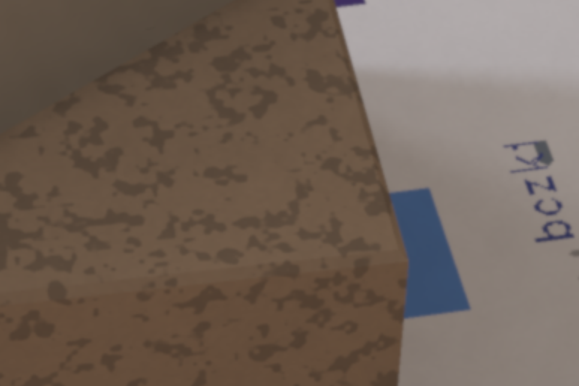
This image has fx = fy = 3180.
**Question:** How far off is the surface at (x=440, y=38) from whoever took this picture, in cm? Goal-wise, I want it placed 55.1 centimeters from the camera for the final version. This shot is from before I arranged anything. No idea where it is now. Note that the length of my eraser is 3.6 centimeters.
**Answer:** 39.7 cm

